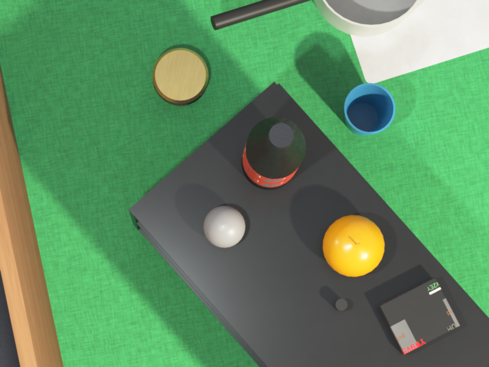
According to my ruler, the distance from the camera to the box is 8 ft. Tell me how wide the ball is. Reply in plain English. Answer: The true width of the ball is 0.2 ft.
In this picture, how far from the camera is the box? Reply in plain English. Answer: Along the camera's viewing axis, the box is 8 ft out.
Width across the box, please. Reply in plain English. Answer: In reality, the box is 0.3 ft wide.
